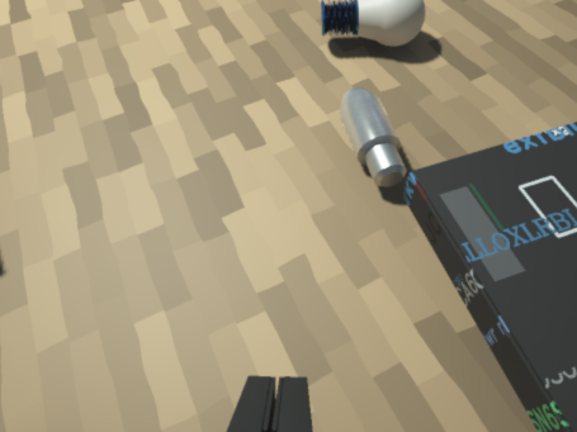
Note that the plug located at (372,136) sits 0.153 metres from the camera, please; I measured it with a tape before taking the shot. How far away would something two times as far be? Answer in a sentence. Going by the figure you gave, it's 0.306 metres.
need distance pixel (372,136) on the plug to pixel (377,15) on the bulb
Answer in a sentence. A straight line from pixel (372,136) on the plug to pixel (377,15) on the bulb would be 0.071 metres long.
